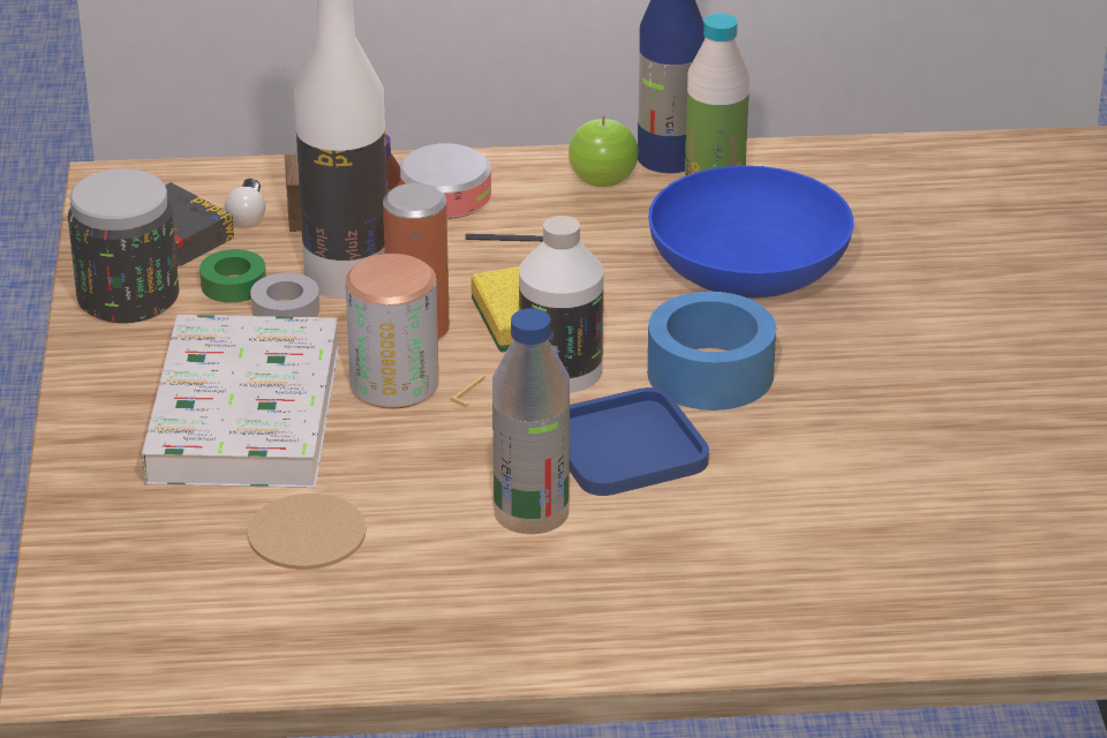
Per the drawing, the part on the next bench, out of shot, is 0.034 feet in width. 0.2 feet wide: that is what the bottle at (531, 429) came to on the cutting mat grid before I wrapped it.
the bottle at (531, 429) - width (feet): 0.2
